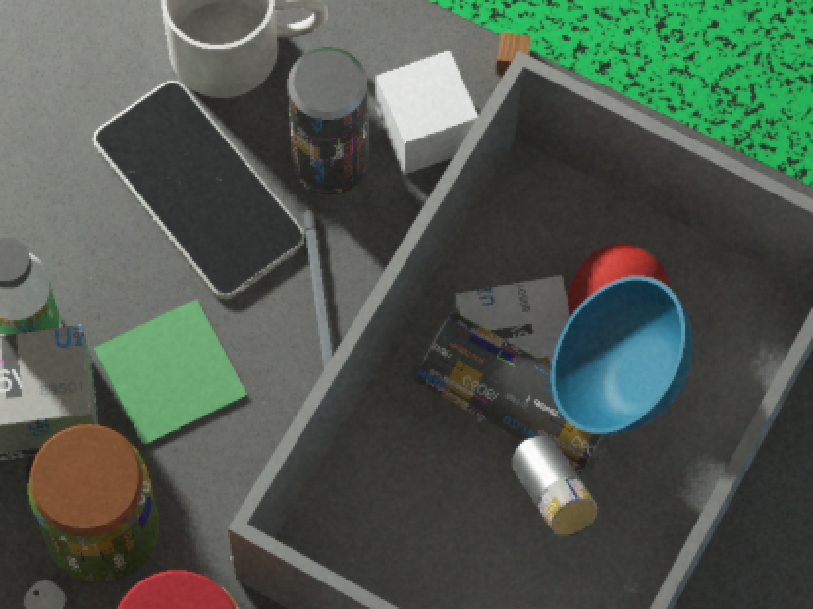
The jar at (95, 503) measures 0.07 m across.
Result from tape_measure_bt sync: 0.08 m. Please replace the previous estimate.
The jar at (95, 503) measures 0.08 m across.
